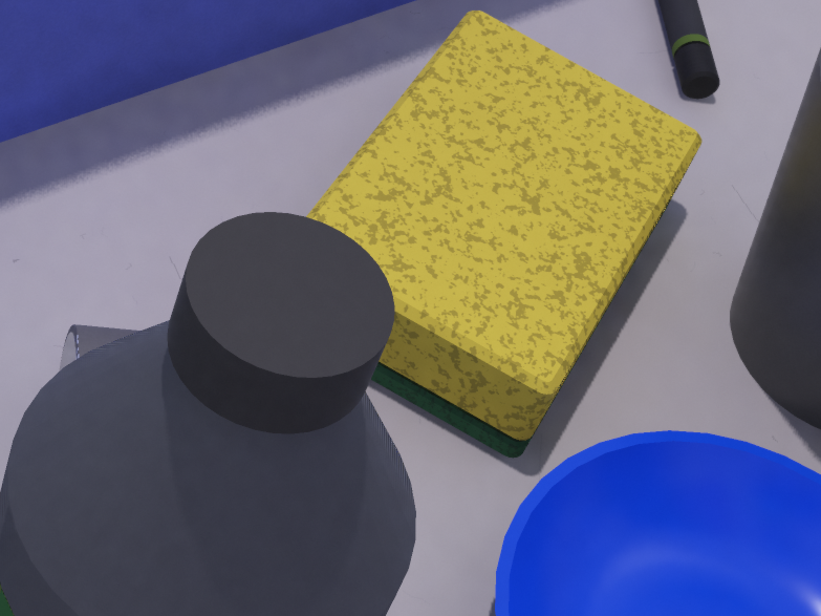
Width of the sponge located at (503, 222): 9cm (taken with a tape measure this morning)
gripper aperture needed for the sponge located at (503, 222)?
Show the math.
Physical size = 9.0 cm (as stated)
There's nothing to calculate: the width is 9.0 cm.
